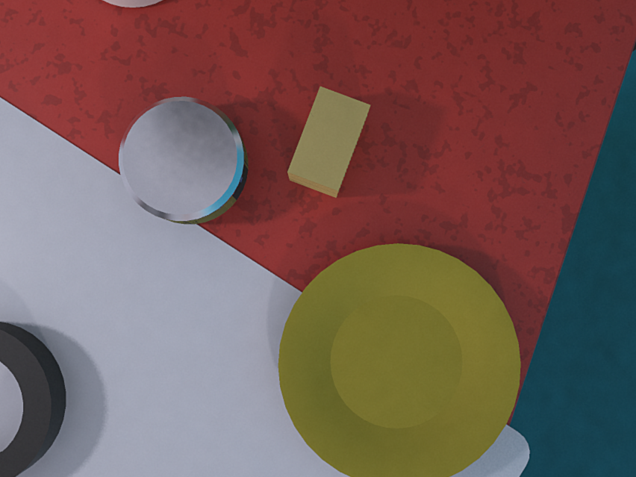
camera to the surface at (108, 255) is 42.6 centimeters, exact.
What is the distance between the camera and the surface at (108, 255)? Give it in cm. 42.6 centimeters
